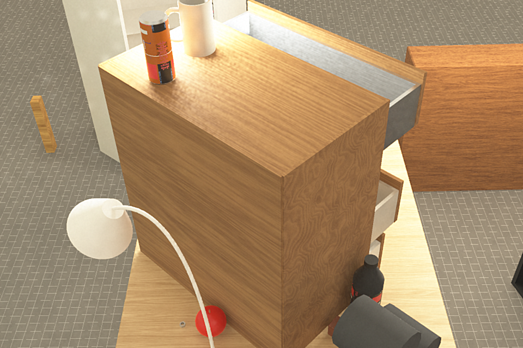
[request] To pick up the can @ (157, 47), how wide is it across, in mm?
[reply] 50
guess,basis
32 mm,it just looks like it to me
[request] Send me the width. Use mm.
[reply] 50
